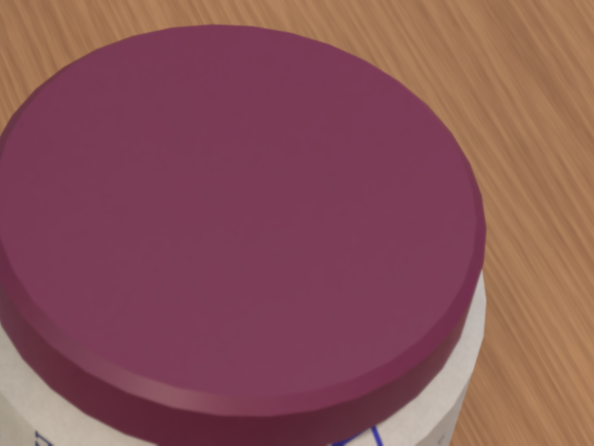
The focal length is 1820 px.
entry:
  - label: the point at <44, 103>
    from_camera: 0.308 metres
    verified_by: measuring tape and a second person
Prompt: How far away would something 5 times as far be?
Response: 1.54 metres

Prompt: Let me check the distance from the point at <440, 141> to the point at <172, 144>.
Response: 0.046 metres

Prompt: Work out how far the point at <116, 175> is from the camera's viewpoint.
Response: 0.3 metres

